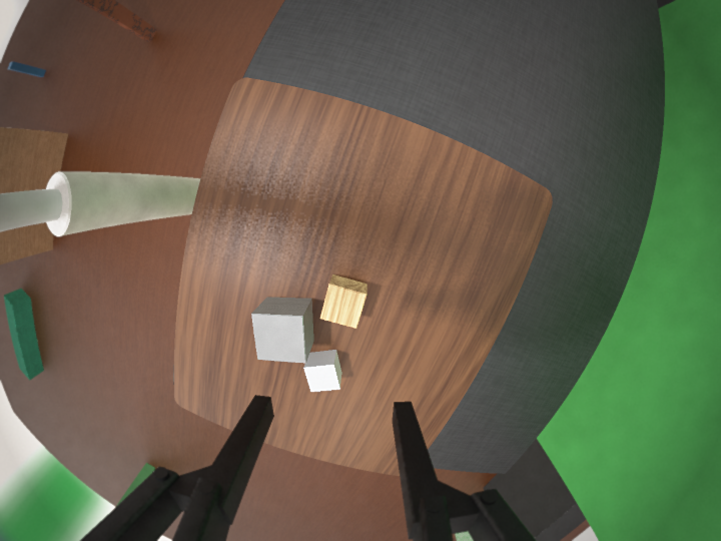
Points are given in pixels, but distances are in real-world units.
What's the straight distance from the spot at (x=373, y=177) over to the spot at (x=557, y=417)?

Going straight from the spot at (x=373, y=177) to the spot at (x=557, y=417) covers 23.4 in.

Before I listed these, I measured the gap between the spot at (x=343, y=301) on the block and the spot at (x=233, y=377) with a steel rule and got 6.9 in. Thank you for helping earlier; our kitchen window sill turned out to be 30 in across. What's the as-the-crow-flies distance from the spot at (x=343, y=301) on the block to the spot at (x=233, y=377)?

The segment joining the spot at (x=343, y=301) on the block and the spot at (x=233, y=377) has a length of 6.9 in.

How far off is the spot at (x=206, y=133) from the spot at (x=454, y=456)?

The straight-line distance between the spot at (x=454, y=456) and the spot at (x=206, y=133) is 51.2 in.

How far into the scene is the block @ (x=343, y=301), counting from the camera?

Relative to the camera, the block @ (x=343, y=301) sits at a depth of 9.4 in.

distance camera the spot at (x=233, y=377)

The z-distance from the camera to the spot at (x=233, y=377) is 11.7 in.

